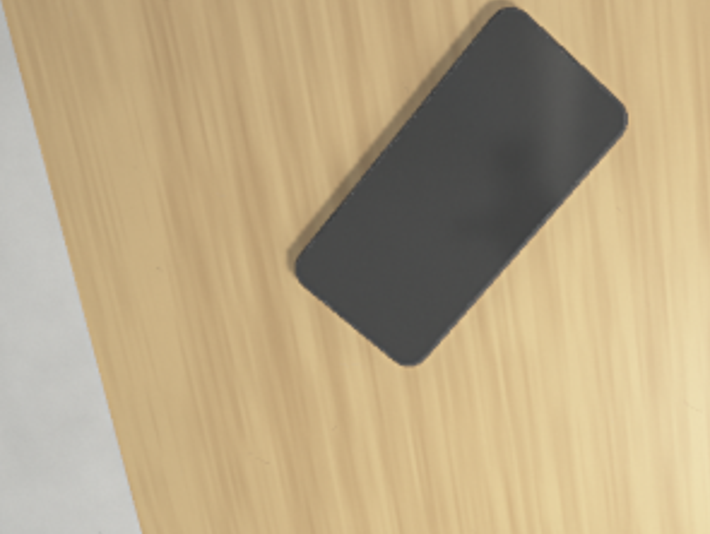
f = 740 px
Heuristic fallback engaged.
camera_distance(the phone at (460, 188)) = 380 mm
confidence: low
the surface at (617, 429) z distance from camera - 320 mm
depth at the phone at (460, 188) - 313 mm
